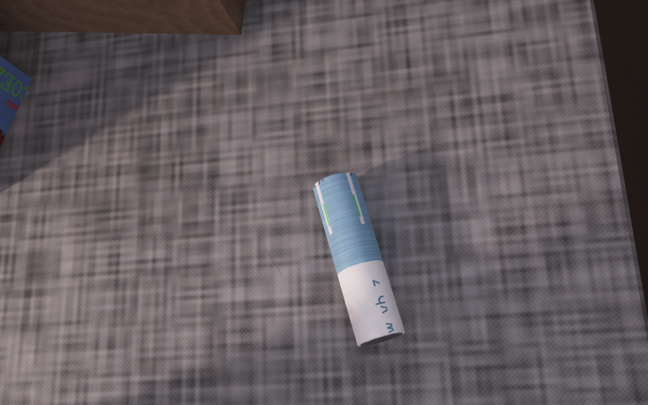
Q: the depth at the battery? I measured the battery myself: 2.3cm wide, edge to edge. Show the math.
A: Physical span = 2.3 cm, as given
Opposite edges: (335, 265), (380, 251)
Span in the image = √((380 − 335)² + (265 − 251)²) = 47 px
Focal length ≈ 680 px
Depth = focal length × physical span ÷ span in the image = 680 × 2.3 ÷ 47 = 33.3 cm
